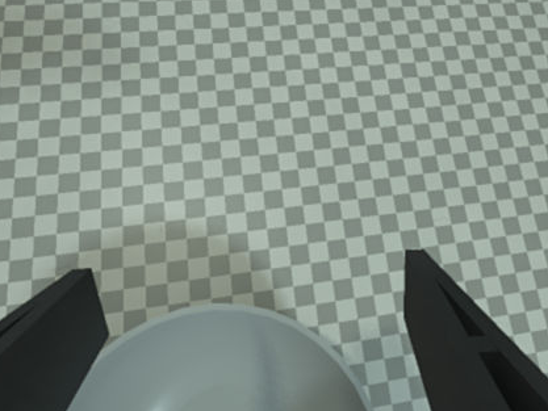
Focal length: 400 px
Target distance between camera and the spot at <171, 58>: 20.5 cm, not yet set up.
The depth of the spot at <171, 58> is 28.3 cm.
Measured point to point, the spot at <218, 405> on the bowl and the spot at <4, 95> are 23.6 cm apart.
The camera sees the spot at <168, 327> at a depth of 21.1 cm.
